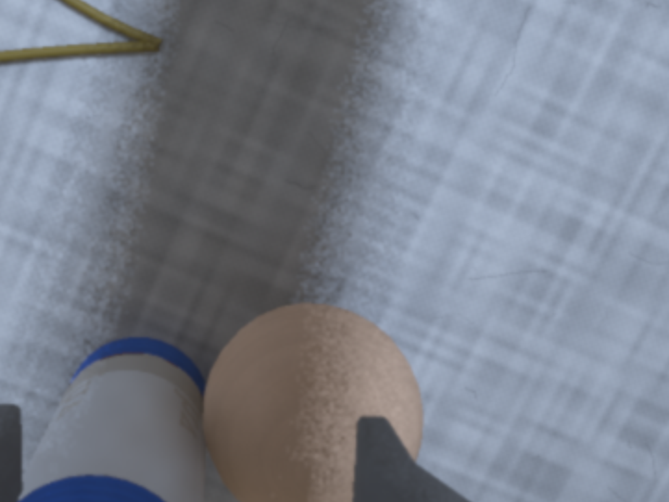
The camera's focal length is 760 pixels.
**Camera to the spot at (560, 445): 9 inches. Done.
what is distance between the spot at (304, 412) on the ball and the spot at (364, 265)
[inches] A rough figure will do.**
Approx. 2 inches

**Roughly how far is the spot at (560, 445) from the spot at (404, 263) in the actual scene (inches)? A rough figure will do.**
Approx. 3 inches

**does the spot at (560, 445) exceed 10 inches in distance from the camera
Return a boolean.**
False

